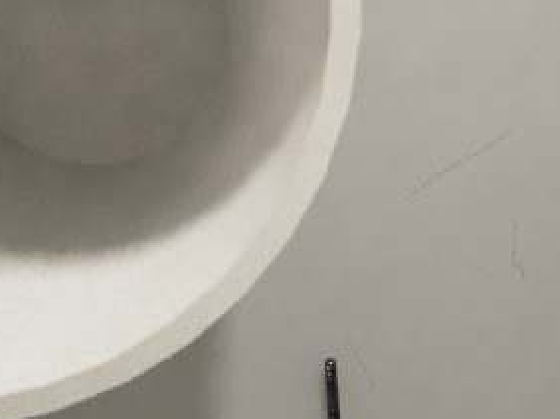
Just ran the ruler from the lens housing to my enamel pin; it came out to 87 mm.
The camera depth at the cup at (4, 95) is 141 mm.
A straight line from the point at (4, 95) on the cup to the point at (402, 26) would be 85 mm long.
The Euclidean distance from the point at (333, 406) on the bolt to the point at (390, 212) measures 47 mm.
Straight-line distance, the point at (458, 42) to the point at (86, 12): 80 mm.
